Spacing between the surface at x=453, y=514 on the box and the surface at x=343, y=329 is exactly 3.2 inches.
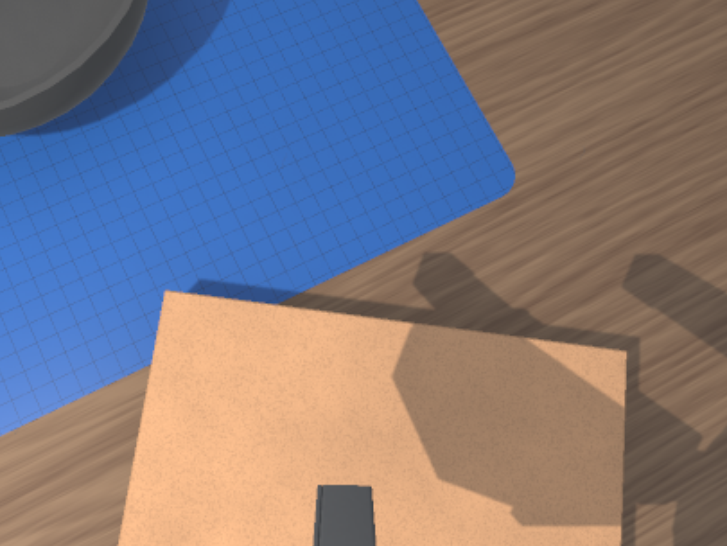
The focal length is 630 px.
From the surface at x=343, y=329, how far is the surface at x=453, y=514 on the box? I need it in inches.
3.2
